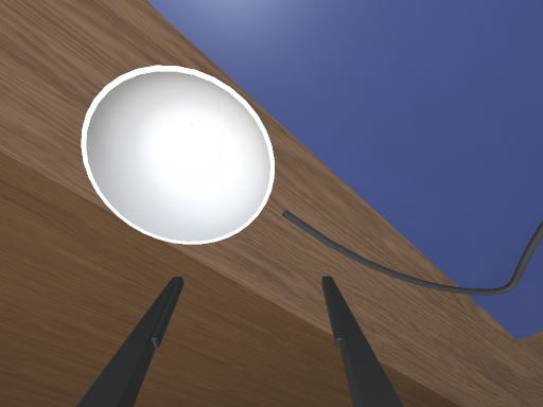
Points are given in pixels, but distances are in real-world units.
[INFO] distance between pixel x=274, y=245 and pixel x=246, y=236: 0.03 metres
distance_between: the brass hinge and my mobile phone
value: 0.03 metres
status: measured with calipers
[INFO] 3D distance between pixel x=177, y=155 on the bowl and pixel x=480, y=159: 0.25 metres
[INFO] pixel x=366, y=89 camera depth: 0.19 metres
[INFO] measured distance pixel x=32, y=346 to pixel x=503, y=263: 2.11 metres
